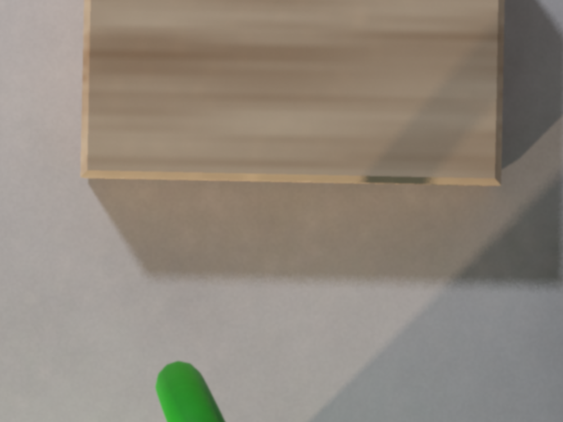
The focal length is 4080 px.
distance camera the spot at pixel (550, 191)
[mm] Approx. 912 mm.
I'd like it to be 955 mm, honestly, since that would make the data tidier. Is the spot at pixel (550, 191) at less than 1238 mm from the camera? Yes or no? Yes.
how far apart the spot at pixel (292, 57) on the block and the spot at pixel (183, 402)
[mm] Approx. 93 mm.
